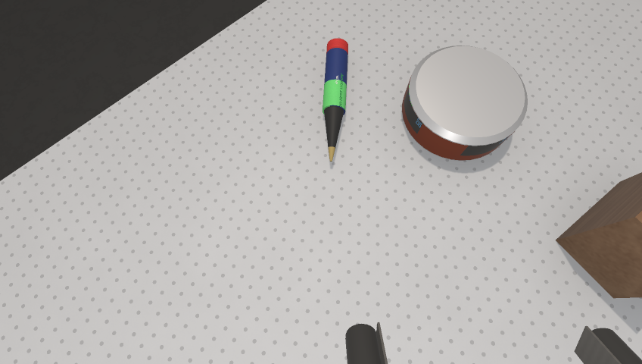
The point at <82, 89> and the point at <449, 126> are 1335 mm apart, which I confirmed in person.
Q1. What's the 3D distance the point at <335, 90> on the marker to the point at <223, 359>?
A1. It comes to 177 mm.

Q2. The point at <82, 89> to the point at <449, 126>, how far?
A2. I get 1335 mm.

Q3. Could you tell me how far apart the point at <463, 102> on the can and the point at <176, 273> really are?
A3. Straight line: 202 mm.

